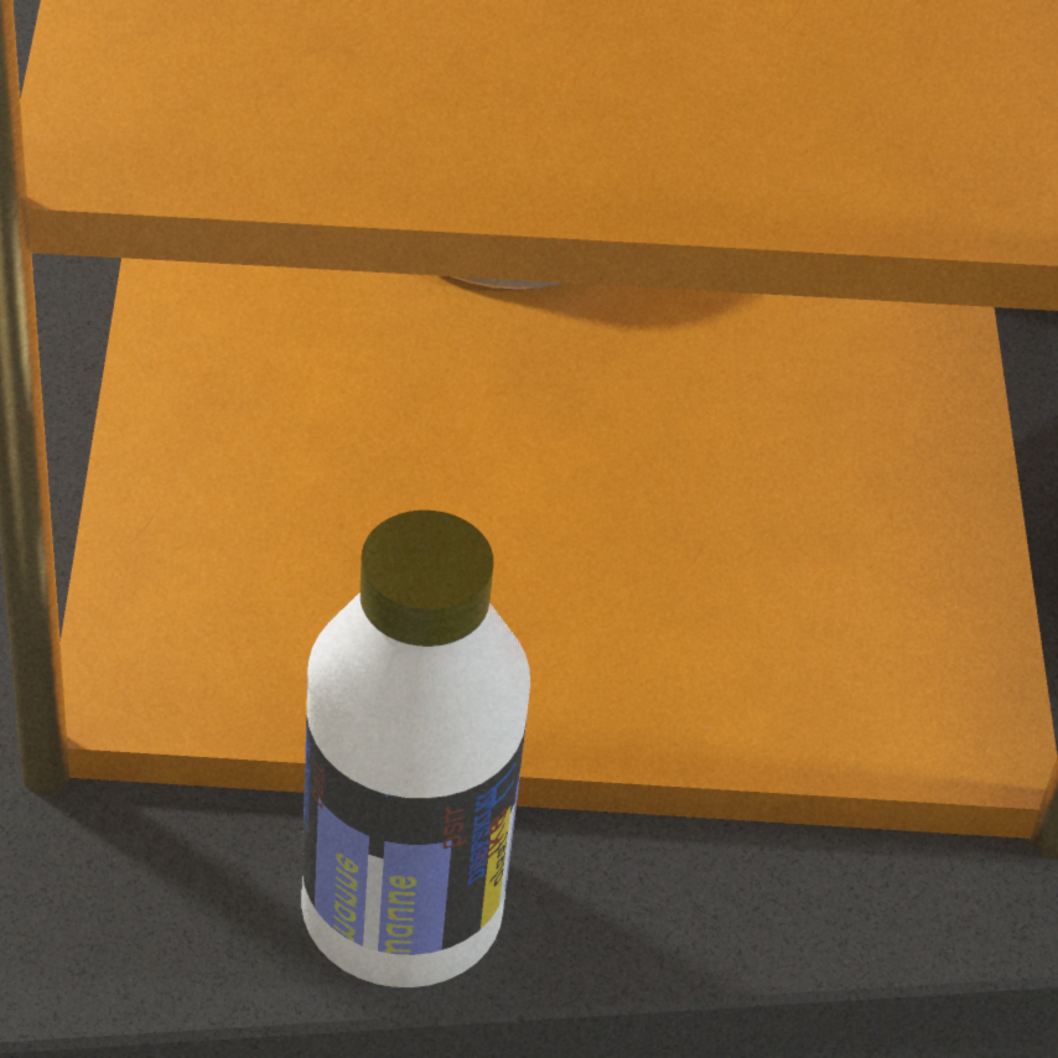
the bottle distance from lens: 66 centimetres
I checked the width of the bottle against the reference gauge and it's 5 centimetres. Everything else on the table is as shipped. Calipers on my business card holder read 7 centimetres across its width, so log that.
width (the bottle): 5 centimetres
